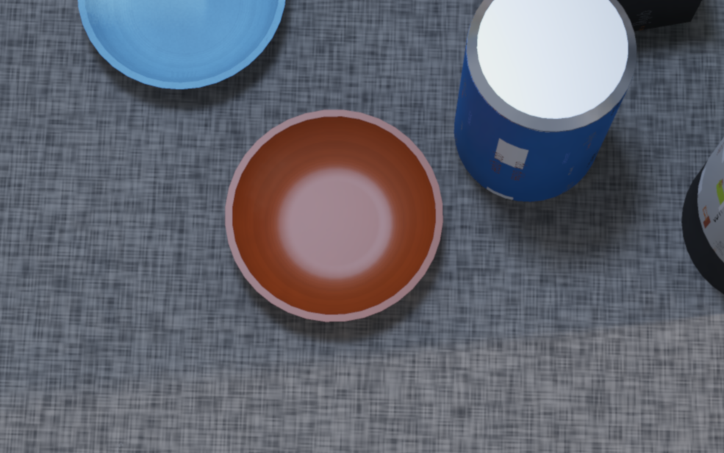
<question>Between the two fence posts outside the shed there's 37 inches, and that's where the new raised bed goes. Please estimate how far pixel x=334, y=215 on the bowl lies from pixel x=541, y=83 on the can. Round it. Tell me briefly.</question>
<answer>It comes to 6 inches.</answer>
